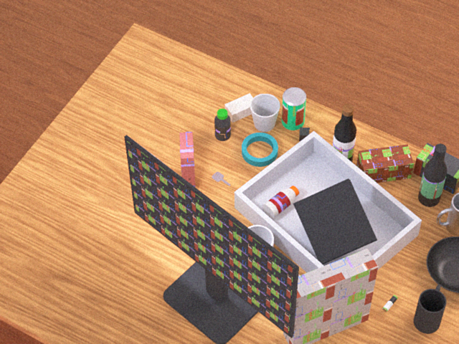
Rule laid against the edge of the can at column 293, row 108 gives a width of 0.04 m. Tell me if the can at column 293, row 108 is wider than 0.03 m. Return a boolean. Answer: true
